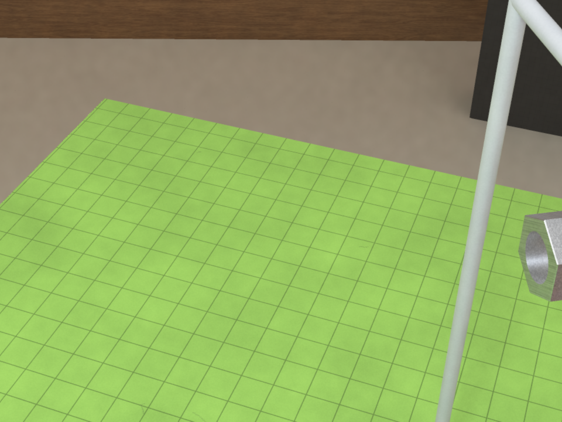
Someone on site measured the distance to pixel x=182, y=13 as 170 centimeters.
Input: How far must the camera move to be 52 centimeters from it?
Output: 118 centimeters.
